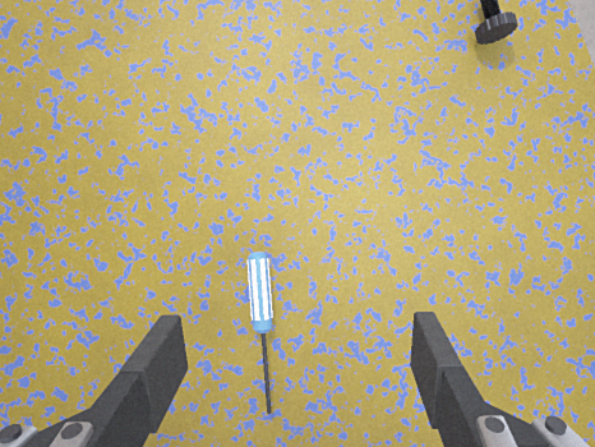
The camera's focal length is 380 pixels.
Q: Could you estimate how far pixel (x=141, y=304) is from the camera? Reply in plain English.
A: That's 29.7 centimetres.
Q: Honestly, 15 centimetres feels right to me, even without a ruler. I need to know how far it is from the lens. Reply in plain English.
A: Roughly 29.7 centimetres from the viewpoint.
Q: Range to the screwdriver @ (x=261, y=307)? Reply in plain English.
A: Around 27.7 centimetres.
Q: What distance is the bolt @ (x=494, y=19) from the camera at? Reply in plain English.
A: Estimated at 26.8 centimetres.
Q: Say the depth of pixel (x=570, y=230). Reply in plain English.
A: It's 28.1 centimetres away.
